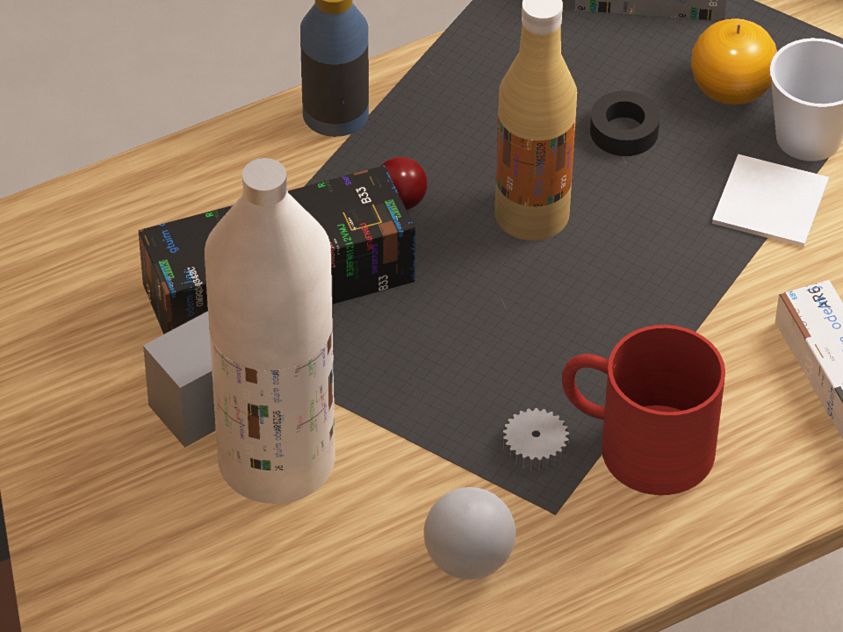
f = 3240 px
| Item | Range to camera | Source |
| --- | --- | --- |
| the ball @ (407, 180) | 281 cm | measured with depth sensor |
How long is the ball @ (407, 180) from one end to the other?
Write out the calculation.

Distance from the camera = 281.0 cm (as stated)
Edge pixels: (396, 157), (421, 200)
Apparent size = √((421 − 396)² + (200 − 157)²) = 50 px
Real size = distance from the camera × apparent size ÷ focal length = 281.0 × 50 ÷ 3240 = 4.3 cm
